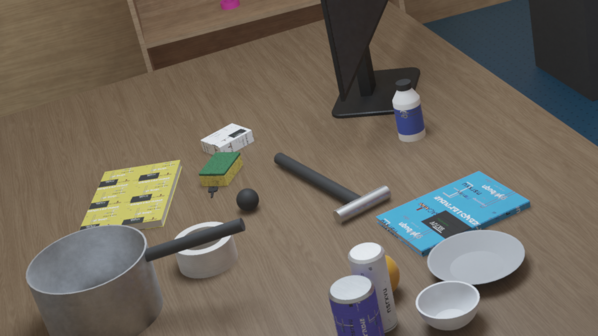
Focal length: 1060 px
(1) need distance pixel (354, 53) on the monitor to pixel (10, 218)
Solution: about 2.5 ft
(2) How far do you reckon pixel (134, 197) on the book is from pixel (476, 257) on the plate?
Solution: about 2.4 ft
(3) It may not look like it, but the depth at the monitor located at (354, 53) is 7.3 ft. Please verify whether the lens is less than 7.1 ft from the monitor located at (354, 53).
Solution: no
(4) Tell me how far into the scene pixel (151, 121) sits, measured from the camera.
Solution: about 8.4 ft
